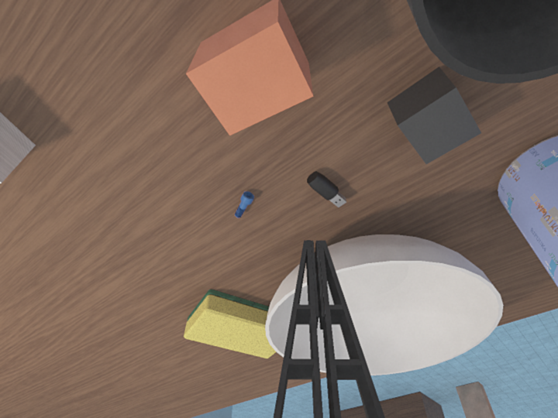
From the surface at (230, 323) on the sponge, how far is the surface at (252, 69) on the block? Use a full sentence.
The 3D distance between the surface at (230, 323) on the sponge and the surface at (252, 69) on the block comes to 0.277 m.
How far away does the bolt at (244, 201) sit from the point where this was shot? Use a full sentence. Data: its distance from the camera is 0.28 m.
Along the camera's viewing axis, the bolt at (244, 201) is 0.28 m out.
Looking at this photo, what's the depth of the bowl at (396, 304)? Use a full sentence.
The range from the camera to the bowl at (396, 304) is 0.383 m.
